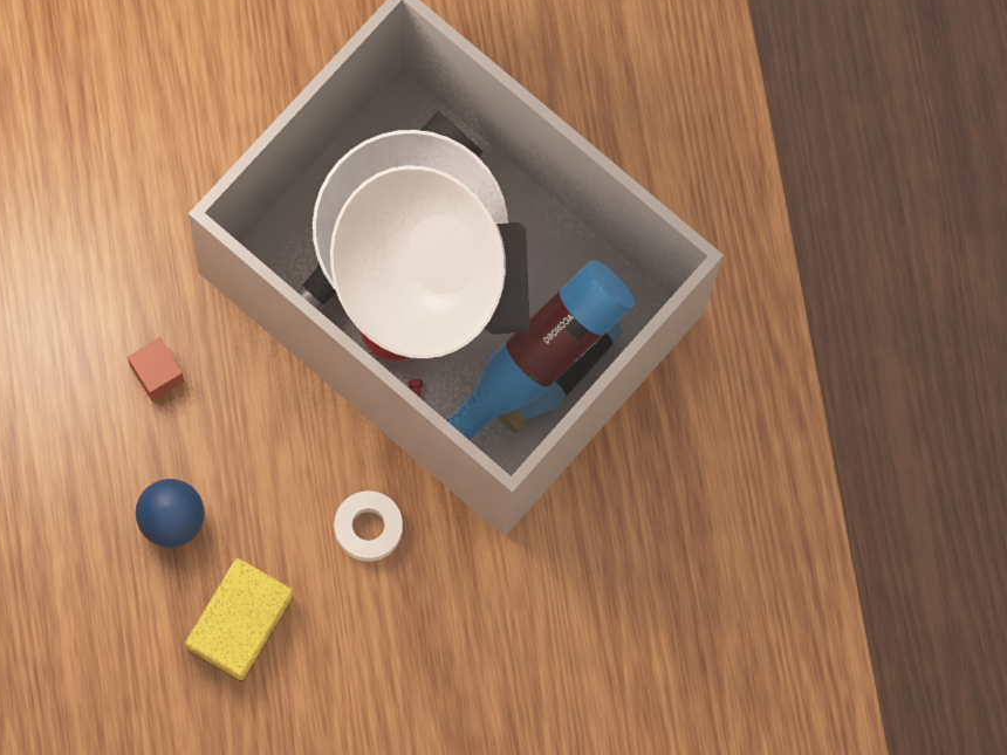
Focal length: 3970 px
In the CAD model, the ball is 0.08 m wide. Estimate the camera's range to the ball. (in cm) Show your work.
Real size = 8.0 cm (given)
Edges: (135, 513), (204, 513)
Size in pixels = 204 - 135 = 69 px
Depth = focal length · real size / size in pixels = 3970 · 8.0 / 69 = 460.3 cm
